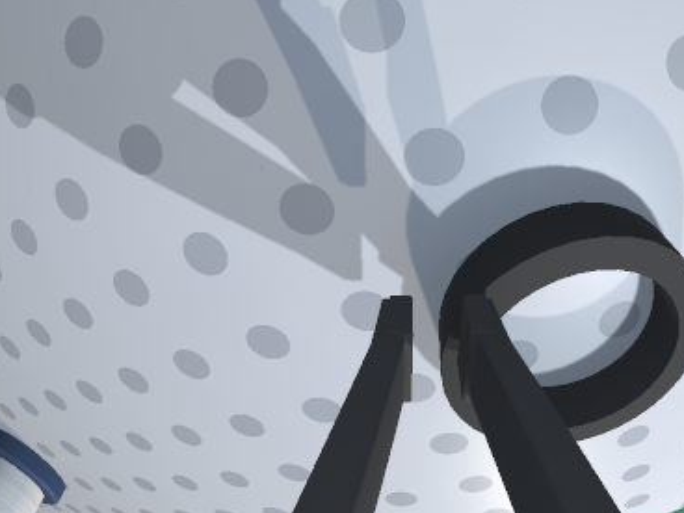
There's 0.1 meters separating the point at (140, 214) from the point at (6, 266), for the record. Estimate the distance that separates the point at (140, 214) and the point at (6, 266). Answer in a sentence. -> The distance from the point at (140, 214) to the point at (6, 266) is 0.1 meters.
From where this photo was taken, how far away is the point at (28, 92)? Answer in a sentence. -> The camera sees the point at (28, 92) at a depth of 0.133 meters.
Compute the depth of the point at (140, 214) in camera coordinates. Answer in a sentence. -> The range from the camera to the point at (140, 214) is 0.152 meters.
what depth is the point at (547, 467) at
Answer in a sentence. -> The depth of the point at (547, 467) is 0.069 meters.
